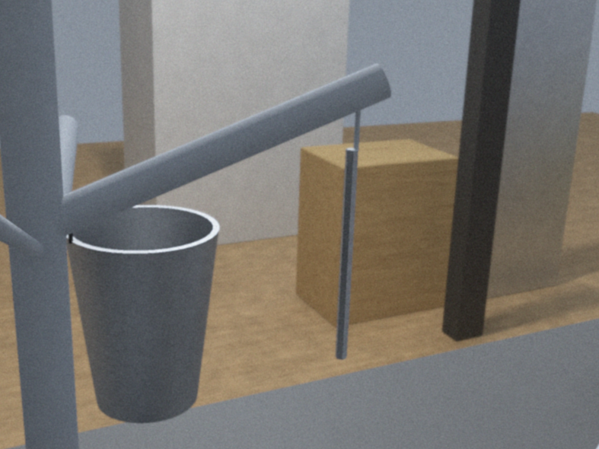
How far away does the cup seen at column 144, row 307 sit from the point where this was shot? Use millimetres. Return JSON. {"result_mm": 373}
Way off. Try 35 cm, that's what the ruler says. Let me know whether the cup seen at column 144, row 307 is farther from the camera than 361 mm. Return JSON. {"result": false}
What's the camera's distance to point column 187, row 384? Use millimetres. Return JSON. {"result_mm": 381}
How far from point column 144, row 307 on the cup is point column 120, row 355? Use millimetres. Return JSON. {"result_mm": 28}
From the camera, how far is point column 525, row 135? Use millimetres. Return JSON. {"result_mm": 2387}
